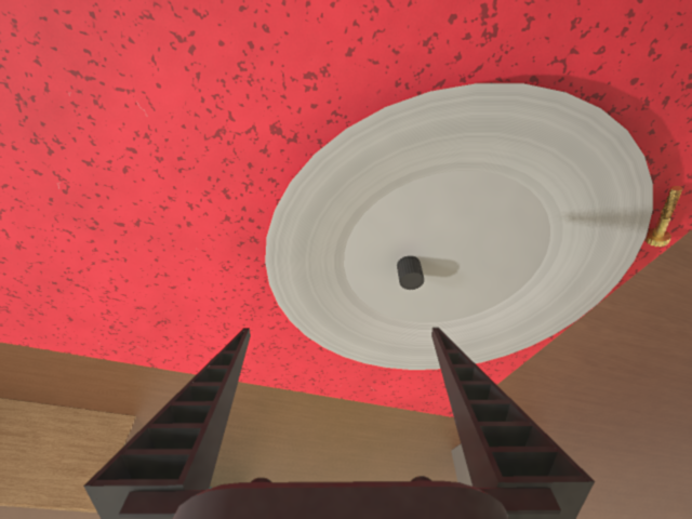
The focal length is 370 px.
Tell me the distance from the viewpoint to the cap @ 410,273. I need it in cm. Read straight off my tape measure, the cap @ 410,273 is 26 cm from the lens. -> 26 cm
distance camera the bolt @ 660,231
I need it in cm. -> approx. 25.4 cm
